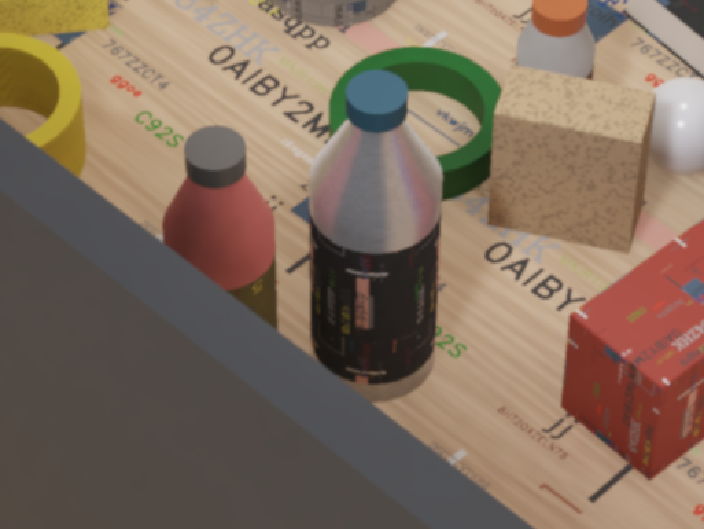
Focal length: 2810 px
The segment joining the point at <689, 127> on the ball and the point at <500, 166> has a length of 0.111m.
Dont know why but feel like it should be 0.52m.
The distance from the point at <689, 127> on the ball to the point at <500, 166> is 0.111m.
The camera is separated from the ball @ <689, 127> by 1.55m.
